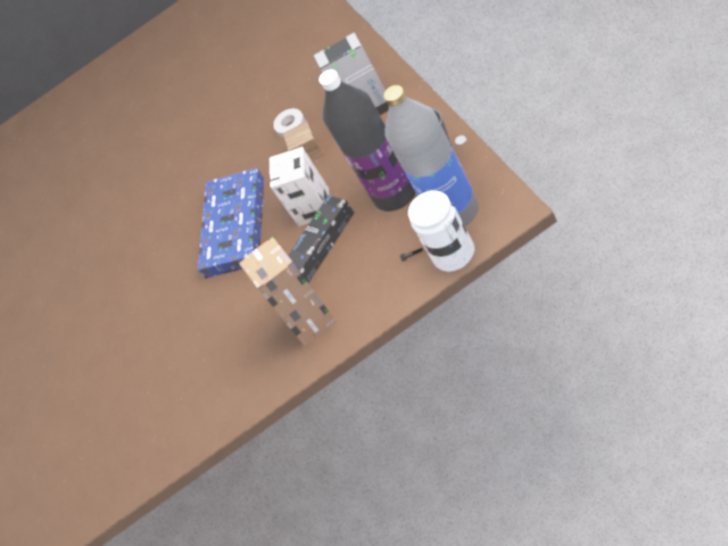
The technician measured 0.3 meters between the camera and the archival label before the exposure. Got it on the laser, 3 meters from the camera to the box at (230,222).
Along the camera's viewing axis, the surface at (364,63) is 2.9 meters out.
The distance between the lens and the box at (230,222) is 3 meters.
